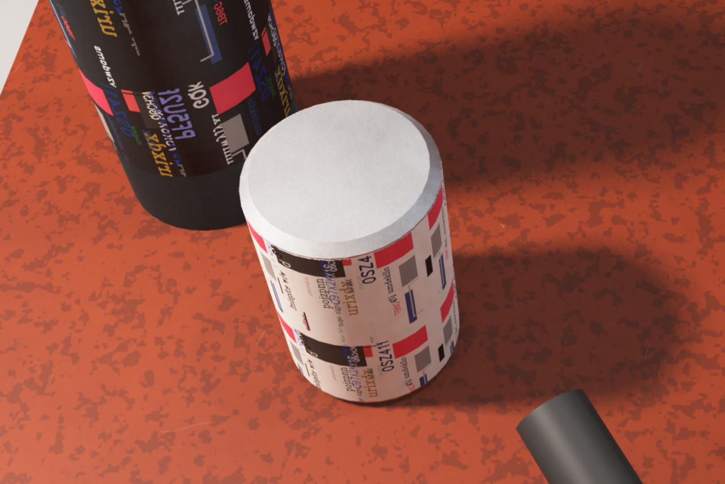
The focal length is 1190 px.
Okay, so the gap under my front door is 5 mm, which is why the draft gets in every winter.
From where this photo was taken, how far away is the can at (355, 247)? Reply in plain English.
Estimated at 408 mm.
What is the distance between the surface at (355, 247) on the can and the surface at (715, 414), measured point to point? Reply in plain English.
Straight line: 170 mm.
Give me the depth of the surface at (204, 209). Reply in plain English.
547 mm or so.
